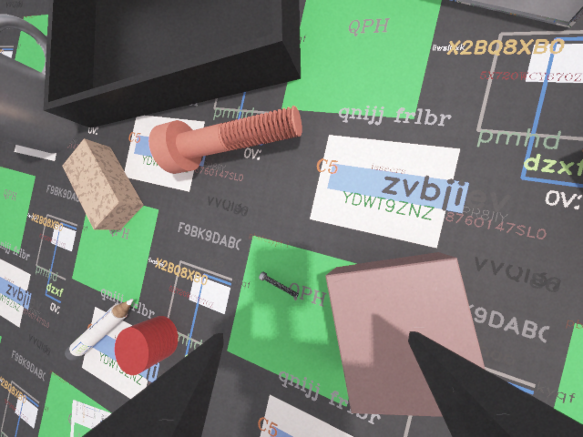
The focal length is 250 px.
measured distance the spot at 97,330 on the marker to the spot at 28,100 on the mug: 9in
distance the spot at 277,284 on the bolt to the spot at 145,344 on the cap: 4in
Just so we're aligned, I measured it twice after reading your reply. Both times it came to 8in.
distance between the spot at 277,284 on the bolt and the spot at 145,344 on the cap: 8in
